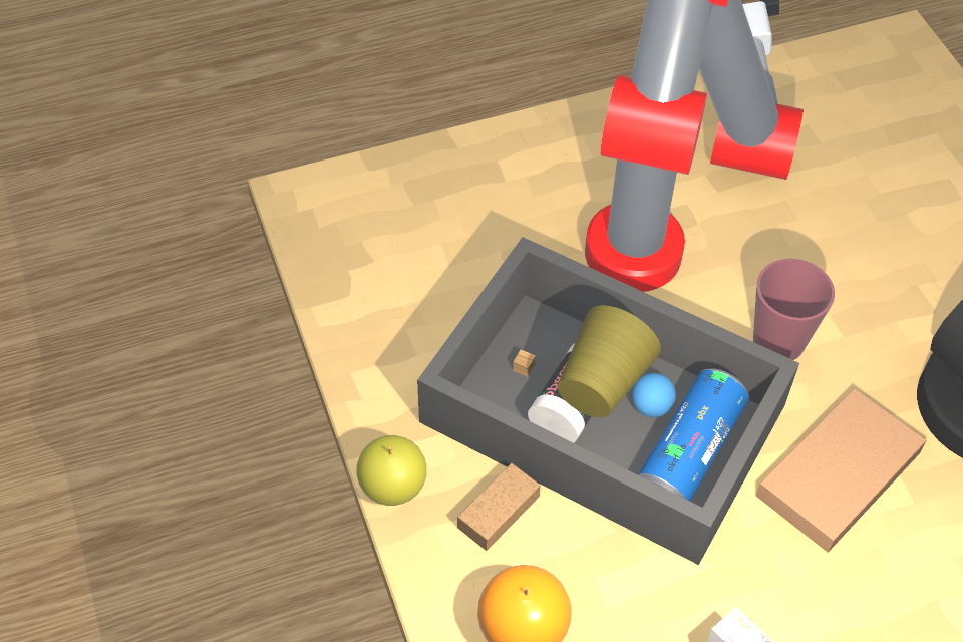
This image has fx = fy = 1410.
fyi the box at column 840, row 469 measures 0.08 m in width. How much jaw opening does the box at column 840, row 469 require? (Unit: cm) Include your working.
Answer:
Actual size = 8.0 cm, as given
So the width is 8.0 cm.
